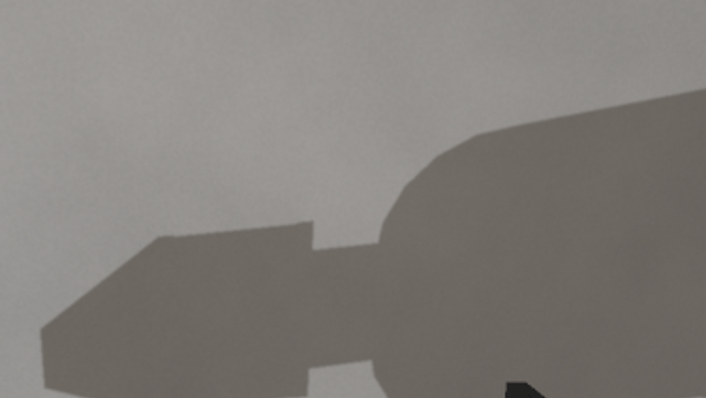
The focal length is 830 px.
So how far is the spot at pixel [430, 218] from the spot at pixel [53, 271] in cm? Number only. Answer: 6.9
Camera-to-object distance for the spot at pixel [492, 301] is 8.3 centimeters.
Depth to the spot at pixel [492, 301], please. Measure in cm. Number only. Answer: 8.3
